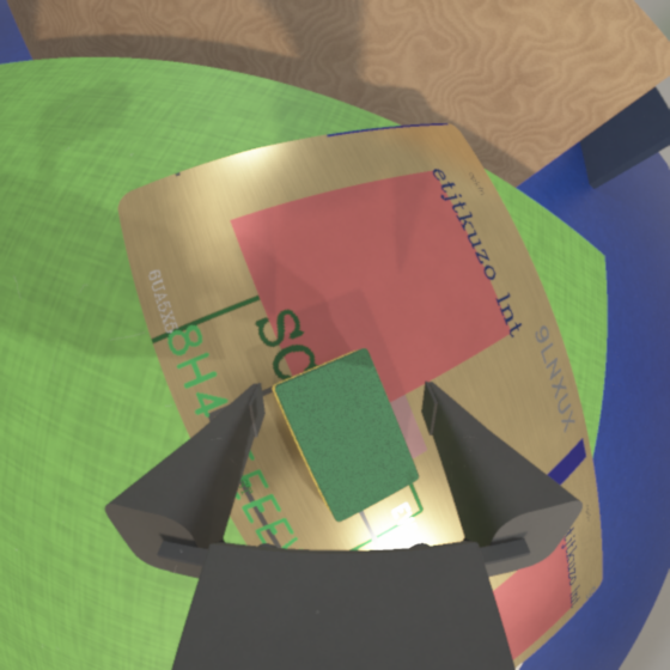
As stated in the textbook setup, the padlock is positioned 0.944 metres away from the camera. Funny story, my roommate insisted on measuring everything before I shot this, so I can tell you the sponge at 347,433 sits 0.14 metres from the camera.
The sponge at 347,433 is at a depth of 0.14 metres.
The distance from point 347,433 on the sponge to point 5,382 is 0.192 metres.
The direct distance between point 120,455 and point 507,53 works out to 0.489 metres.
